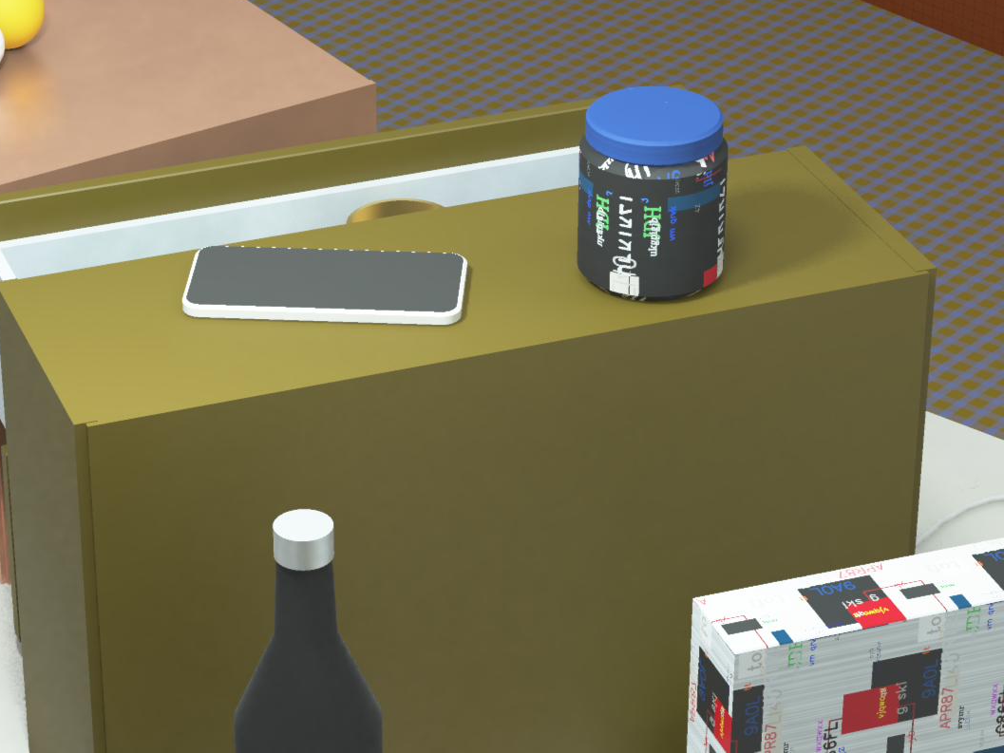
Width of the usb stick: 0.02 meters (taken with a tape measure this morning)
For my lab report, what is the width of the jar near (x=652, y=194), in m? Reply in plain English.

Probably around 0.08 meters.

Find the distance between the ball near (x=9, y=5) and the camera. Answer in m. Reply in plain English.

Close to 2.23 meters.

